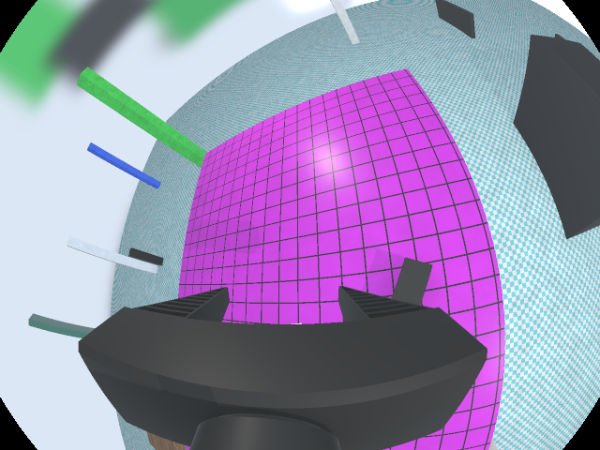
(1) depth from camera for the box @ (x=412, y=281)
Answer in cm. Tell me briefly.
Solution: About 26.2cm.
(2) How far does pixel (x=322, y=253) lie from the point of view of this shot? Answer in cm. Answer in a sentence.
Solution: I'd estimate 39.8cm.
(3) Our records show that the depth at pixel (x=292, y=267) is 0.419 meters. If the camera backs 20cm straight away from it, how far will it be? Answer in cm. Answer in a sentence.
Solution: That comes to 61.9cm.
